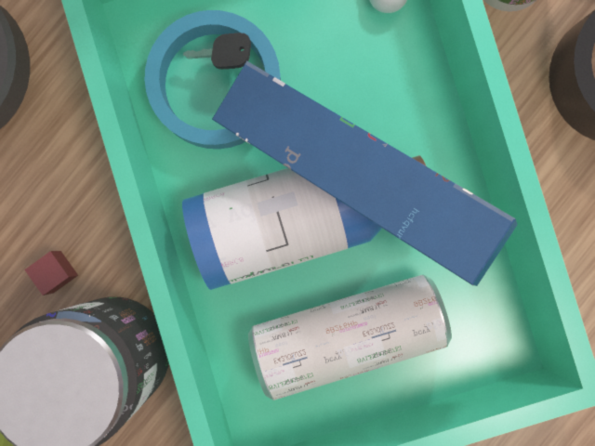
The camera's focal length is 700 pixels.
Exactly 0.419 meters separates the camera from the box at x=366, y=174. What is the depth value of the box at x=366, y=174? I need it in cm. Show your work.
Depth = 41.9 cm (from the question)
So the depth is 41.9 cm.
